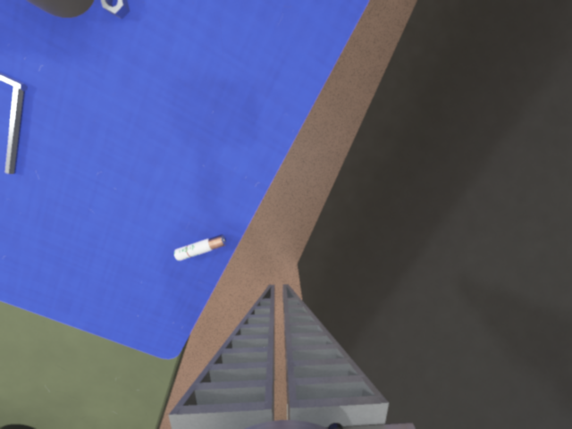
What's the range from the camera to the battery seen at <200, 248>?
around 18 centimeters
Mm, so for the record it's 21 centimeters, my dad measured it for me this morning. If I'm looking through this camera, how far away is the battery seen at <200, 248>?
21 centimeters
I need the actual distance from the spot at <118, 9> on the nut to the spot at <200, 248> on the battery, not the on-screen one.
around 19.6 centimeters
